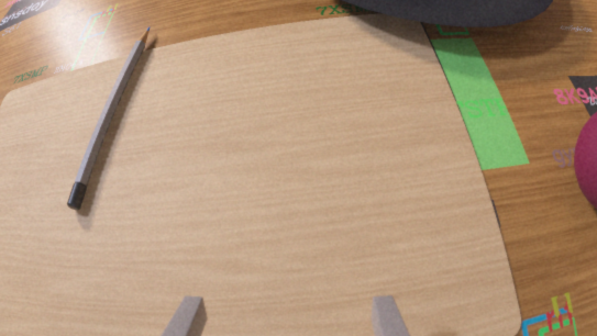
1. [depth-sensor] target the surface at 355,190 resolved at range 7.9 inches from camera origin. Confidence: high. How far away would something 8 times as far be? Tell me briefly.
That comes to 63.2 inches.
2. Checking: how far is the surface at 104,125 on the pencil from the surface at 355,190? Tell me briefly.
It comes to 7.2 inches.
